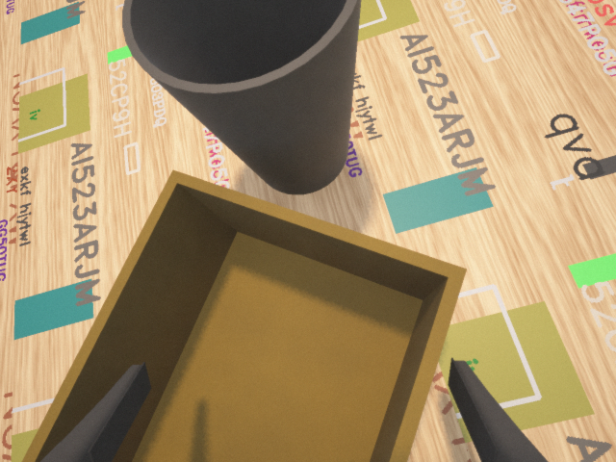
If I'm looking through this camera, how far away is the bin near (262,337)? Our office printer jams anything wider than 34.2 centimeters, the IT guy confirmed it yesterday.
Along the camera's viewing axis, the bin near (262,337) is 18.9 centimeters out.
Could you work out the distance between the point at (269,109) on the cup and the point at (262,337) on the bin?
The direct distance between the point at (269,109) on the cup and the point at (262,337) on the bin works out to 11.7 centimeters.
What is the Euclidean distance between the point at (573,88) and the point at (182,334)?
The direct distance between the point at (573,88) and the point at (182,334) works out to 24.5 centimeters.
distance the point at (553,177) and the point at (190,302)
In the real scene, the point at (553,177) and the point at (190,302) are separated by 19.5 centimeters, point to point.
